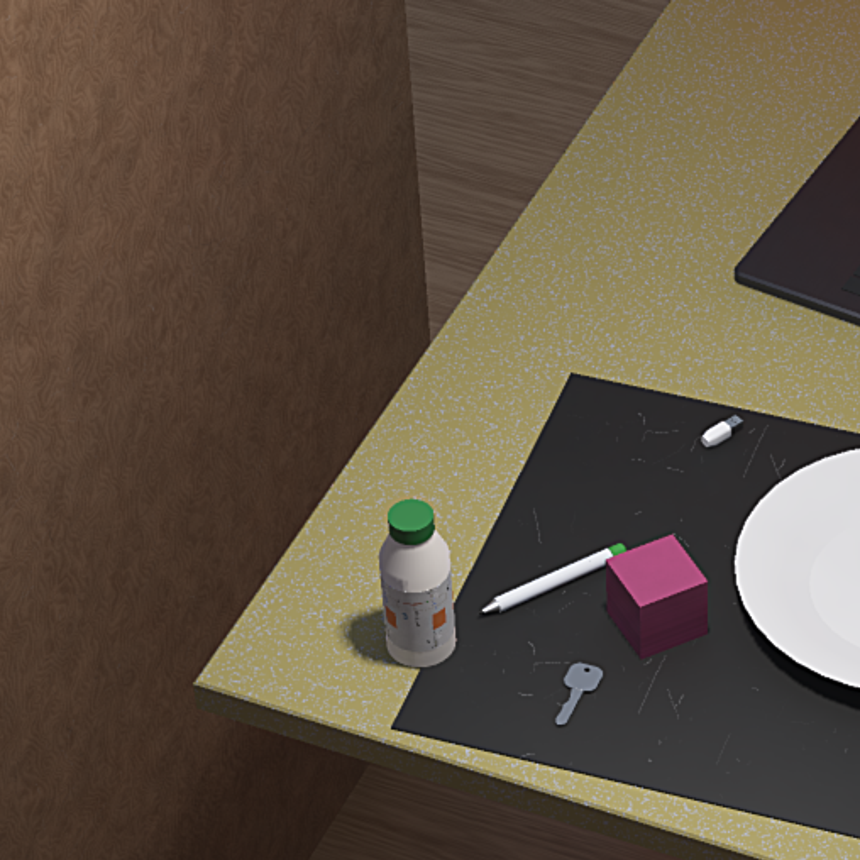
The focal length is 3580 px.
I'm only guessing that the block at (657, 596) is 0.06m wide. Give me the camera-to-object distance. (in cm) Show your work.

Real size ≈ 7.2 cm
Endpoints: (610, 614), (705, 577)
Size in the image = √((705 − 610)² + (614 − 577)²) = 102 px
Depth = focal length × real size ÷ size in the image = 3580 × 7.2 ÷ 102 = 252.7 cm
